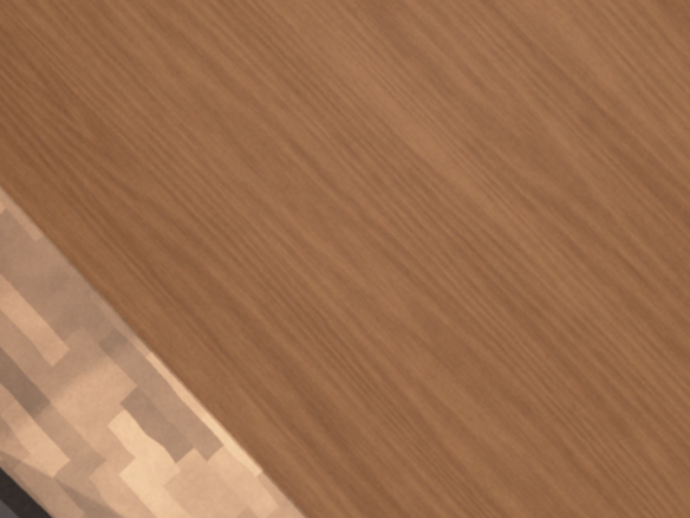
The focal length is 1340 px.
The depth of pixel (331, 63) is 1.95m.
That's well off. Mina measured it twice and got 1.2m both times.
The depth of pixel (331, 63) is 1.2m.
